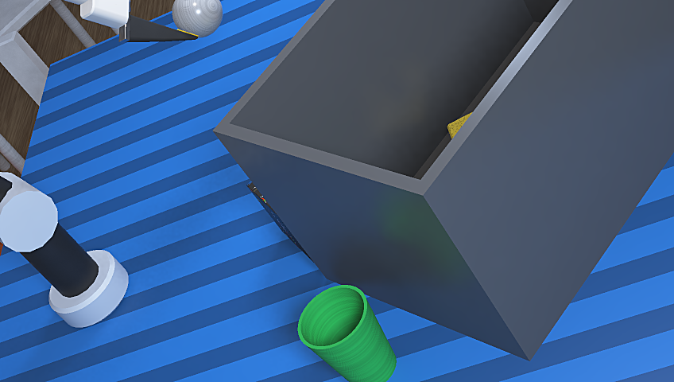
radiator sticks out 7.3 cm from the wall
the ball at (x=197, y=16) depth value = 133.9 cm
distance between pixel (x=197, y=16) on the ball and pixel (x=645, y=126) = 50.8 cm
